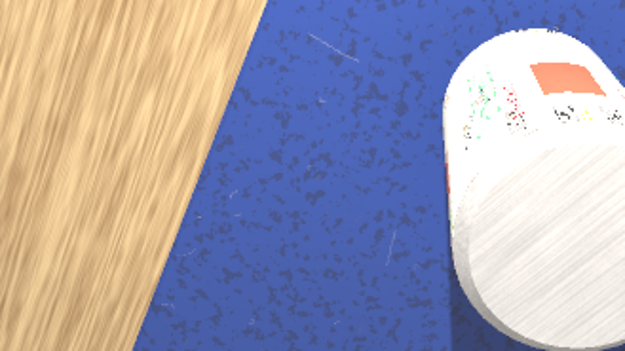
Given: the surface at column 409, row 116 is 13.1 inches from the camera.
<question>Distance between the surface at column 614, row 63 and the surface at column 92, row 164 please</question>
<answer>40.9 inches</answer>
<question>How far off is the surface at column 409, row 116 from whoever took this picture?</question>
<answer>13.1 inches</answer>
